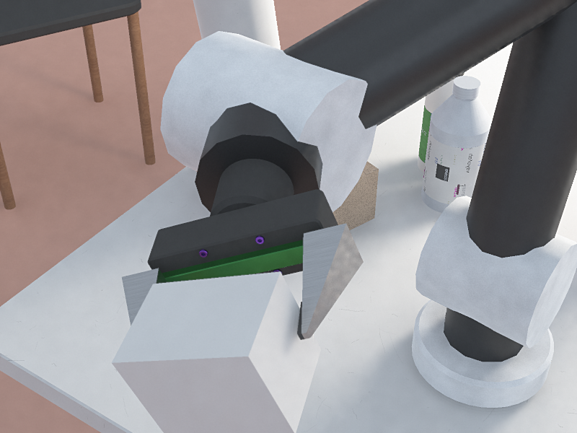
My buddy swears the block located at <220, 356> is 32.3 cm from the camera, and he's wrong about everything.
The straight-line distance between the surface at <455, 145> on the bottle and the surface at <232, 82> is 46.8 cm.
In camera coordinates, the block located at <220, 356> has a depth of 36.9 cm.
